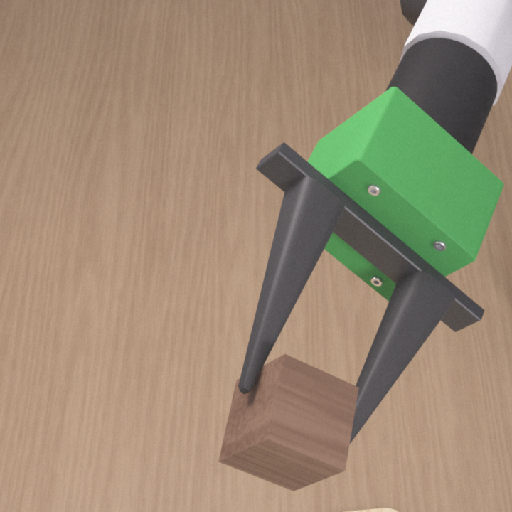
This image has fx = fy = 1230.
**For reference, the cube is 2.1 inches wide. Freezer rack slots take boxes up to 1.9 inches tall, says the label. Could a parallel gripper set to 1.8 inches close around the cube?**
no

